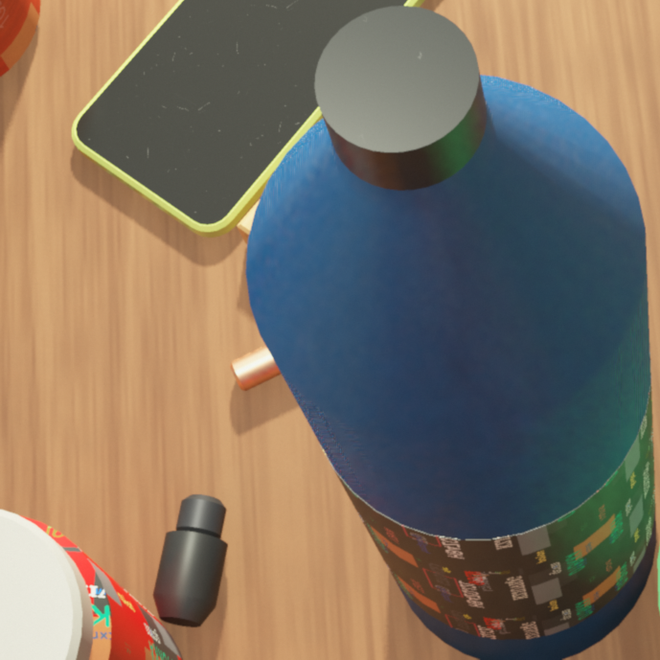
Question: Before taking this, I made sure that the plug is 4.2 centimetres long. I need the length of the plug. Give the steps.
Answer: Physical span ≈ 4.2 cm (given)
No estimate is needed, so the answer is 4.2 cm.
